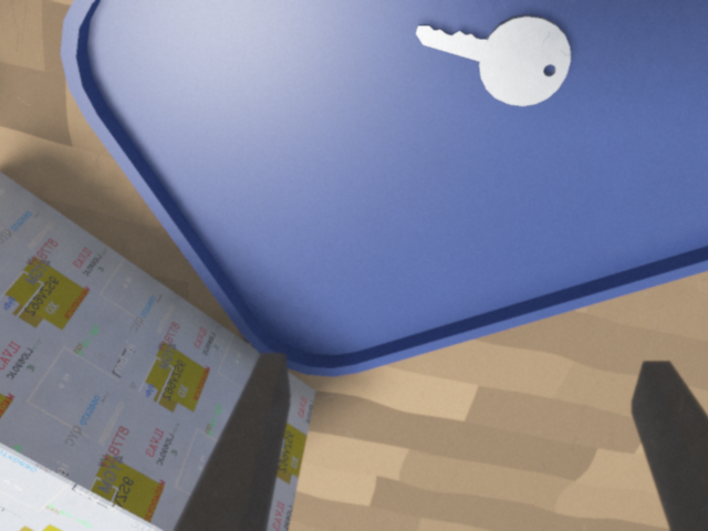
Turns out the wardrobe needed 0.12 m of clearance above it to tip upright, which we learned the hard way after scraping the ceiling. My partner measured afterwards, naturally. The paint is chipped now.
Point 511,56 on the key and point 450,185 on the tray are 0.05 m apart.
